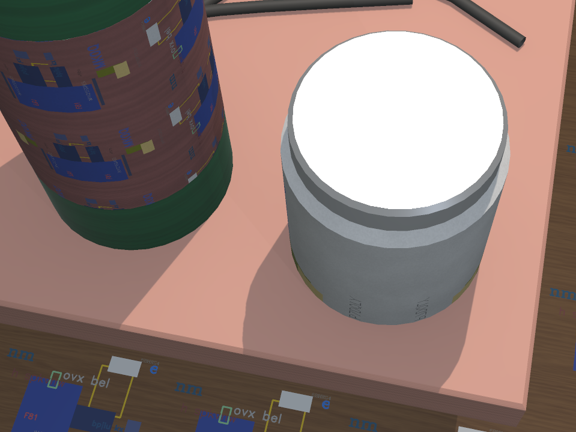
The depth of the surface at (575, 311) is 45.6 in.
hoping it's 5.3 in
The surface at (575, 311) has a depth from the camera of 45.6 in.
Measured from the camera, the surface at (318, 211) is 14.2 in away.
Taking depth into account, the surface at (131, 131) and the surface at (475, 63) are 5.1 in apart.
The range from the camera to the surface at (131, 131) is 14.5 in.
